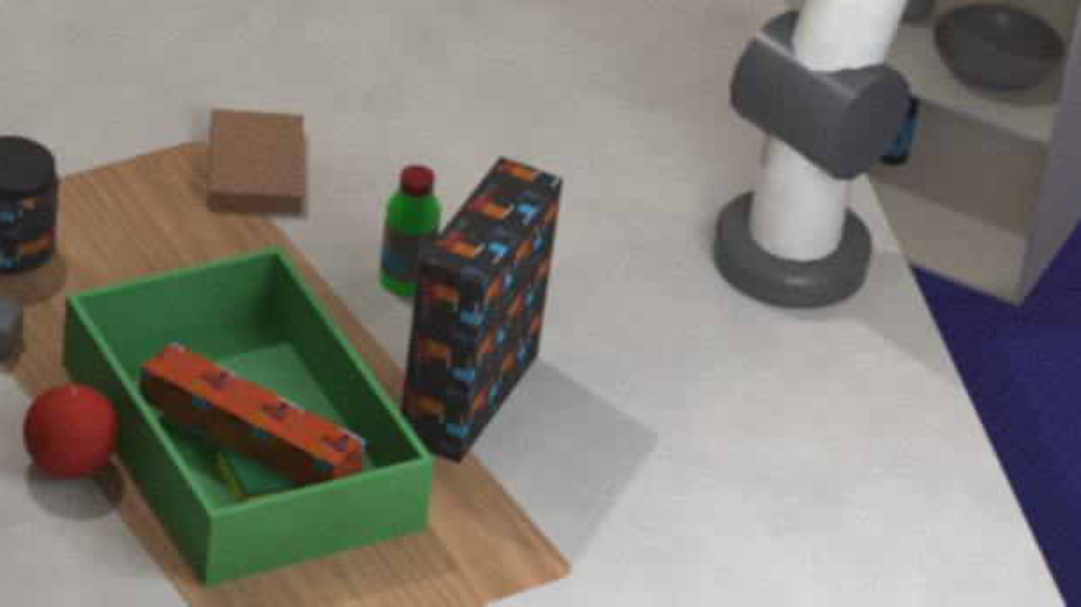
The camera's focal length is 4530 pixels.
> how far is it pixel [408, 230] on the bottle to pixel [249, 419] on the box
About 0.29 m.
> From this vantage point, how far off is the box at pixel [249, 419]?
About 3.73 m.
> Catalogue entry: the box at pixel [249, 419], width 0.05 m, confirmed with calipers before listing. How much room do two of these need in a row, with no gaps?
0.1 m.
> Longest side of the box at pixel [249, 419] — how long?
About 0.19 m.
